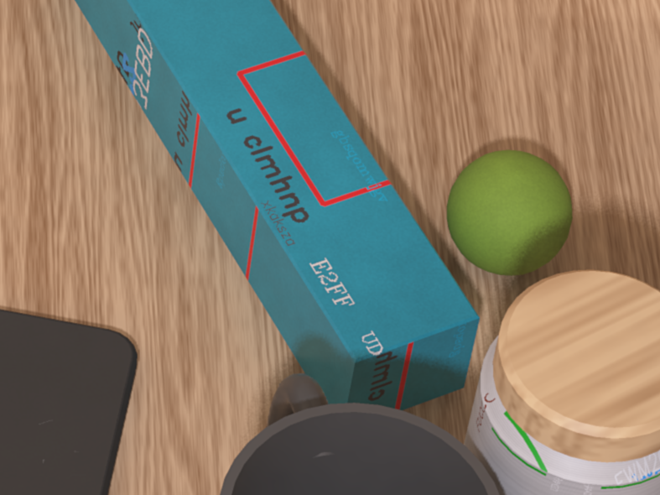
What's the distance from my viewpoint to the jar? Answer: 96 cm
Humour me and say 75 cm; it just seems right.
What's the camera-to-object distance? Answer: 96 cm
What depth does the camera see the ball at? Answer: 113.1 cm
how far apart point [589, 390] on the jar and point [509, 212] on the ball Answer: 17.7 cm
